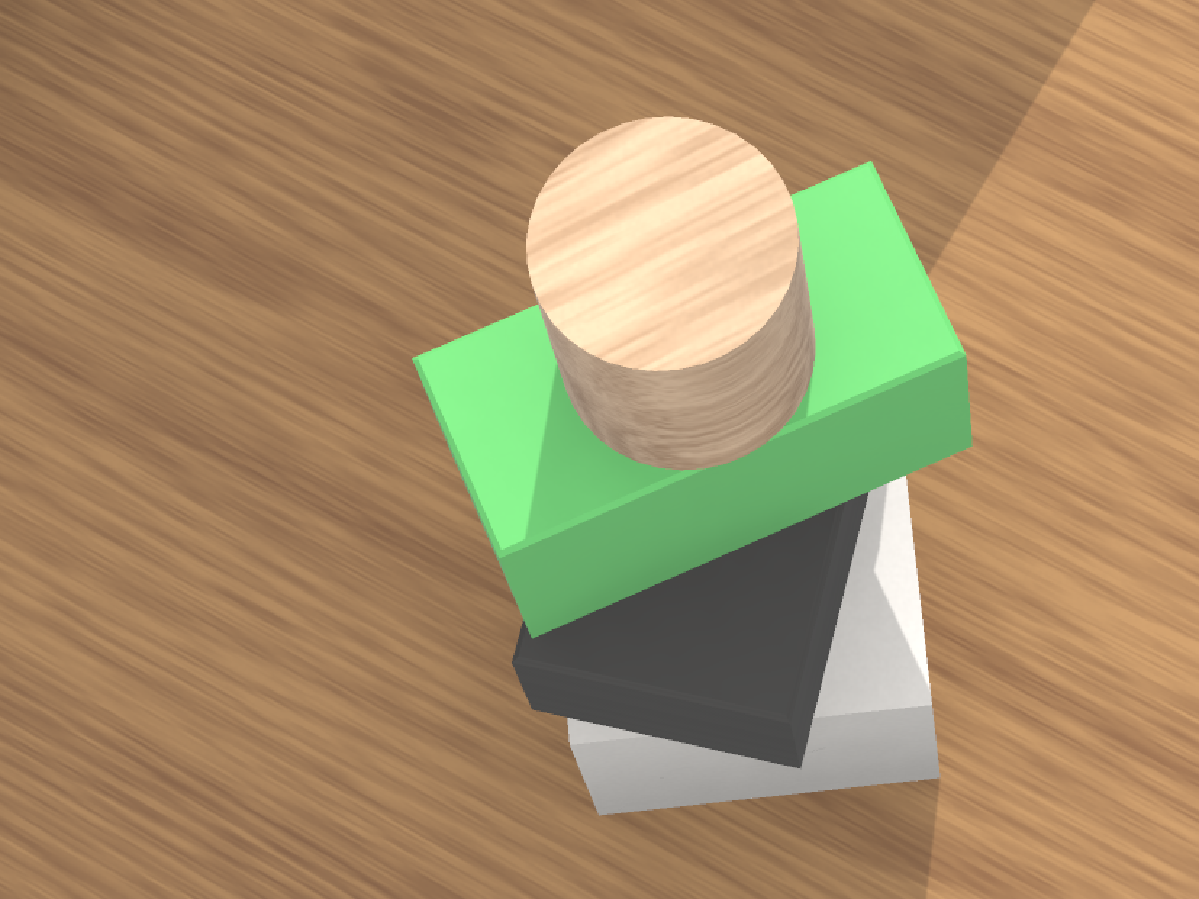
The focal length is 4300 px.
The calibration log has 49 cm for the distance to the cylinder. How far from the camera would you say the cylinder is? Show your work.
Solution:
Distance = 49.0 cm (your figure)
No estimate is needed, so the answer is 49.0 cm.
